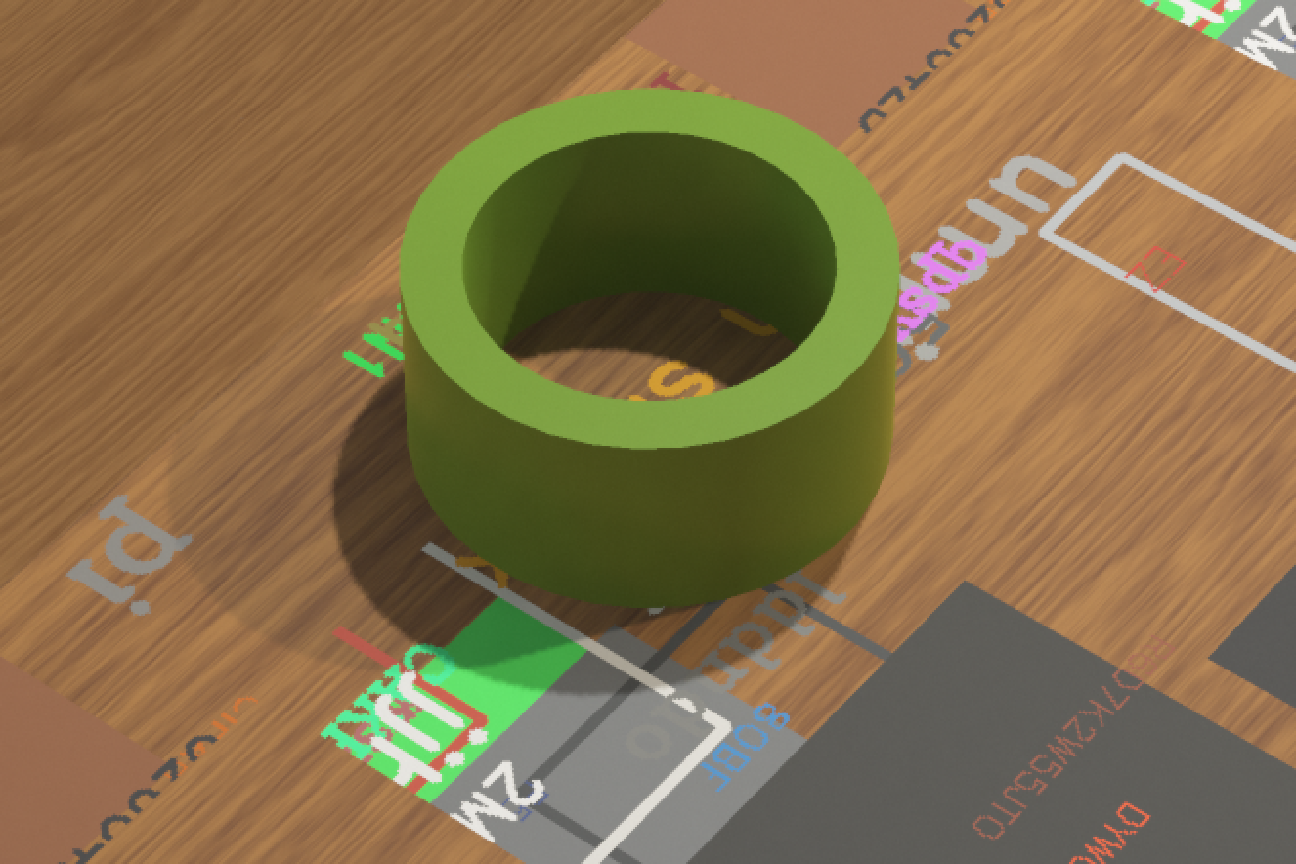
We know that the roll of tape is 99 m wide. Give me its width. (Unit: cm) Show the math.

99 m can't be right, so I'll go by the picture.
Depth: about 113.4 cm
Edges: (403, 347), (896, 347)
Apparent size = 896 - 403 = 493 px
Focal length: about 5640 px
True size = depth * apparent size / focal length = 113.4 * 493 / 5640 = 9.9 cm
